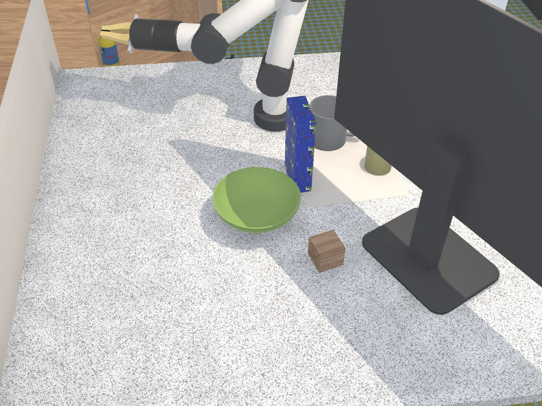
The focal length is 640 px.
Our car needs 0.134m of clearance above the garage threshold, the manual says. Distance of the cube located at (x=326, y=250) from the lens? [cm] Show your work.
True size ≈ 6.9 cm
Edge pixels: (309, 256), (343, 245)
Apparent size = √((343 - 309)² + (256 - 245)²) = 36 px
Depth = focal length · true size / apparent size = 640 · 6.9 / 36 = 122.7 cm
